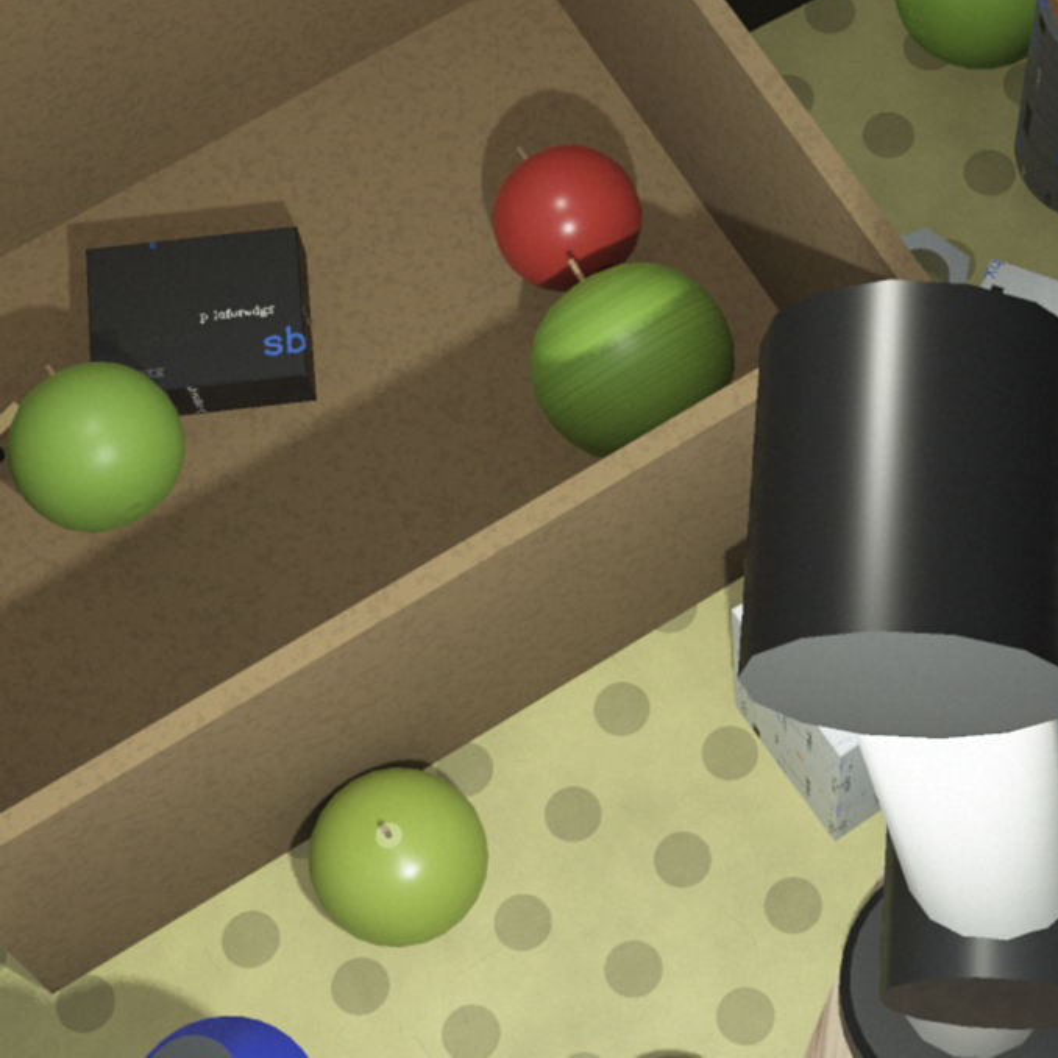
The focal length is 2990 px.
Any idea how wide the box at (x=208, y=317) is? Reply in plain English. That'd be about 0.09 m.
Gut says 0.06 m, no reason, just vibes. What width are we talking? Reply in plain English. About 0.09 m across.
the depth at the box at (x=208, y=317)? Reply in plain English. Close to 1.22 m.
